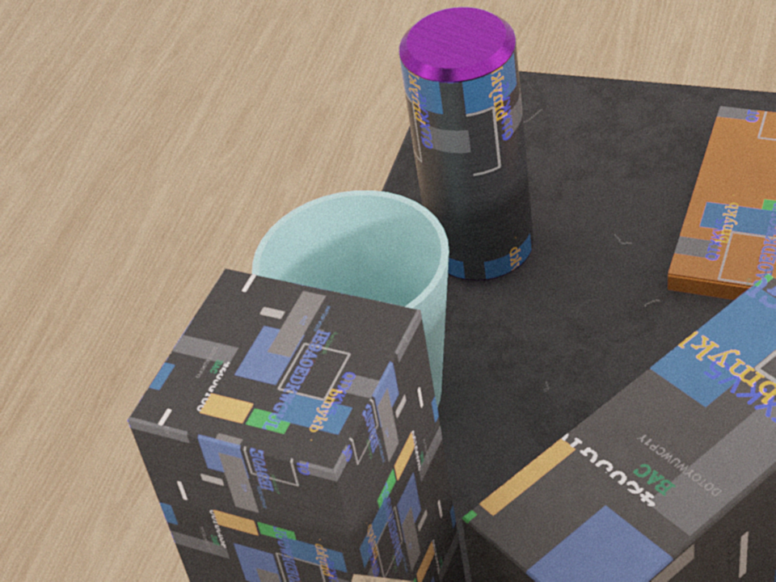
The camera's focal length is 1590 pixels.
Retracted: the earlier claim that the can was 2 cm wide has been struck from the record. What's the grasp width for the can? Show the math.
Depth ≈ 74.3 cm
Edge pixels: (414, 152), (524, 135)
Size in pixels = √((524 − 414)² + (152 − 135)²) = 111 px
True size = depth × size in pixels / focal length = 74.3 × 111 / 1590 = 5.2 cm
